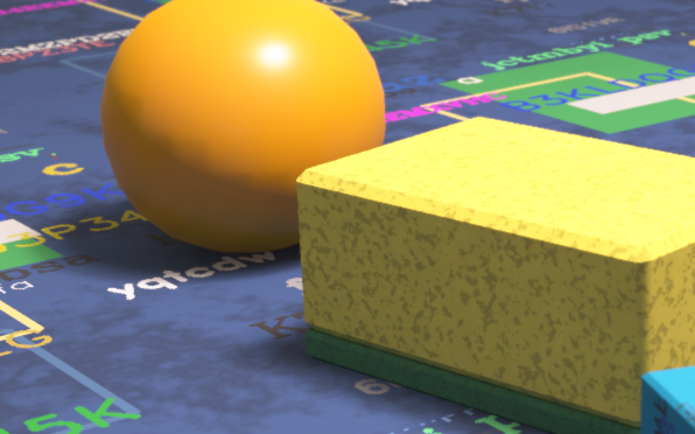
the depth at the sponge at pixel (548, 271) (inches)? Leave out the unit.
13.5

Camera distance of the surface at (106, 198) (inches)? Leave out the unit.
20.3

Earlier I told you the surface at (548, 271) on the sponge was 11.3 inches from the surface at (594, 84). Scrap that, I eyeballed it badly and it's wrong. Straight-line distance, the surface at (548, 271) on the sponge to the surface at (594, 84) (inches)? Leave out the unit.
11.1

